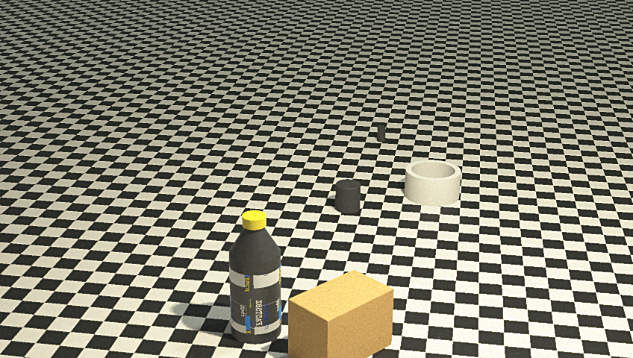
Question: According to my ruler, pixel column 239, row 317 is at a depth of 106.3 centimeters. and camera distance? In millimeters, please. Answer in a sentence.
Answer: That's 1063 millimetres.

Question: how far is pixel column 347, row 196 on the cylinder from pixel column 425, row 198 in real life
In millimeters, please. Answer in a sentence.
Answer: I get 127 millimetres.

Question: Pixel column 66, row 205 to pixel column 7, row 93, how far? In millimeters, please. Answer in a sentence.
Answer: I get 634 millimetres.

